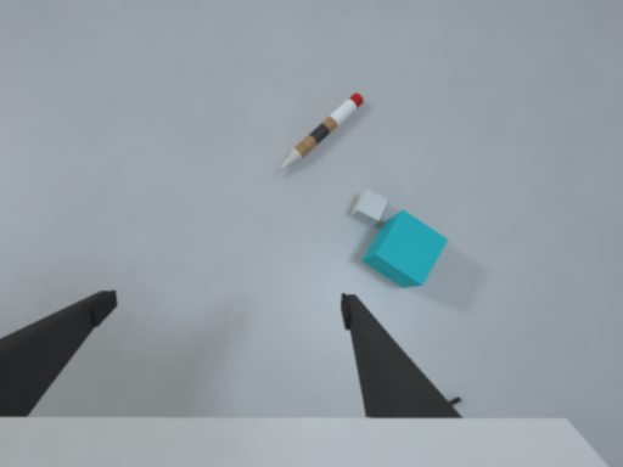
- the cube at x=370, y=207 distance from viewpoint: 30.3 cm
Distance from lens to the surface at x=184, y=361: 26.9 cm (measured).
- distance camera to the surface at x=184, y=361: 26.9 cm
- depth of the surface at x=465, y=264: 30.8 cm
